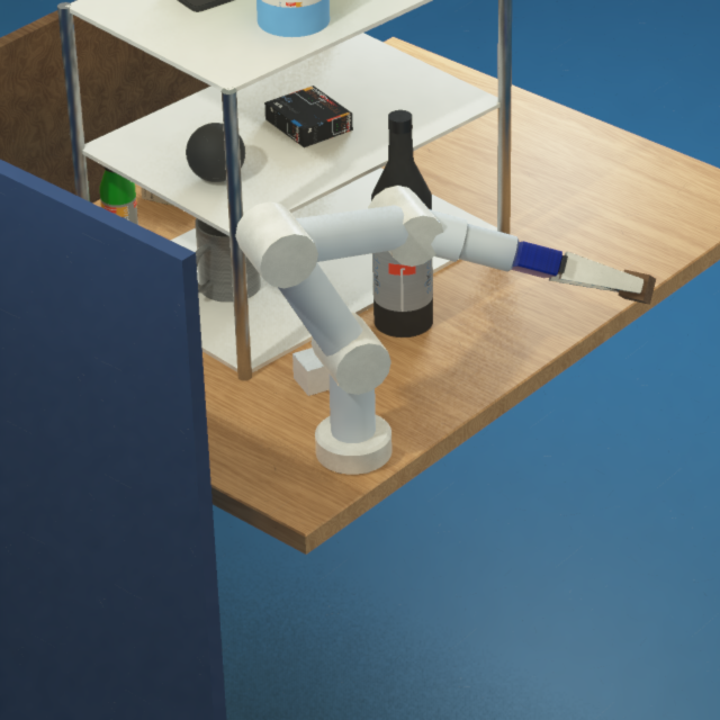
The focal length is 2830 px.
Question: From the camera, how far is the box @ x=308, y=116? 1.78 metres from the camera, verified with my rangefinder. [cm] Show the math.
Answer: Depth = 178.0 cm (your figure)
There's nothing to calculate: the depth is 178.0 cm.
